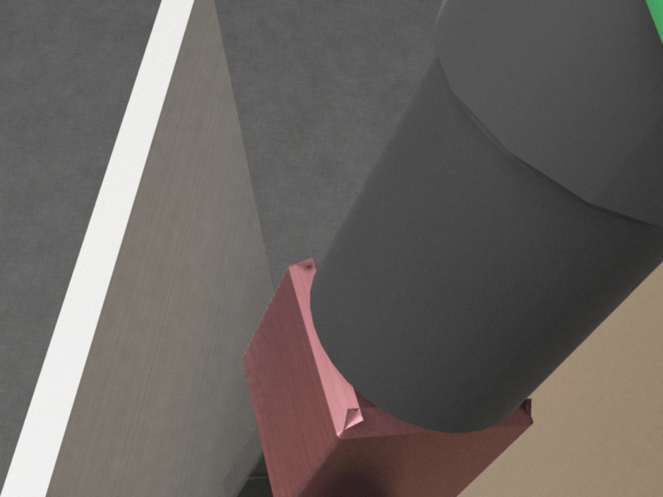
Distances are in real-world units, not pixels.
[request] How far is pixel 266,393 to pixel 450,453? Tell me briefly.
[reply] Estimated: 2 inches.
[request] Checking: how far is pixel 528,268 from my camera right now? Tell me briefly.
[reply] Roughly 5.6 inches from the viewpoint.
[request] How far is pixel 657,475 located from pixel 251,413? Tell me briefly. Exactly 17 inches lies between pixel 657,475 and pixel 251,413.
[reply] I get 17 inches.
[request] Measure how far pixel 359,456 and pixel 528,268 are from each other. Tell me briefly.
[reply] I get 2.8 inches.
